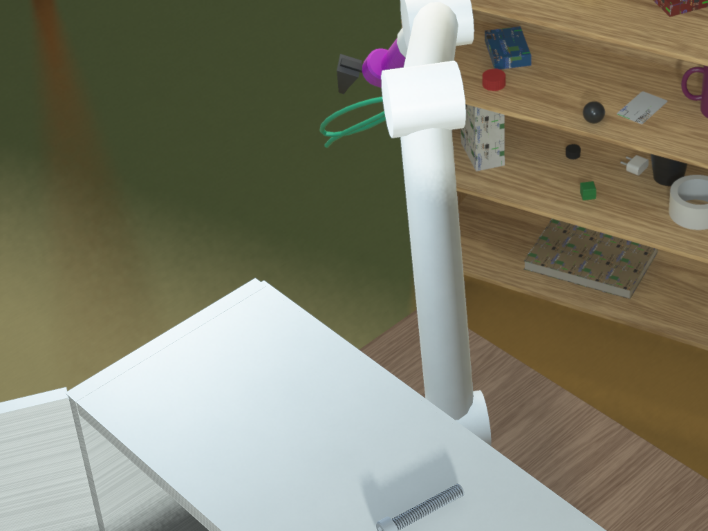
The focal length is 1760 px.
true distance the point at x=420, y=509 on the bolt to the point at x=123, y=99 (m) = 2.9
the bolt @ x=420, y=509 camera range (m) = 1.2
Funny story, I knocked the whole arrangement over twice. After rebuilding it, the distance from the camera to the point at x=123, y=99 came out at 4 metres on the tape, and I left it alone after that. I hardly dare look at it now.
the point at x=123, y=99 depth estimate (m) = 4
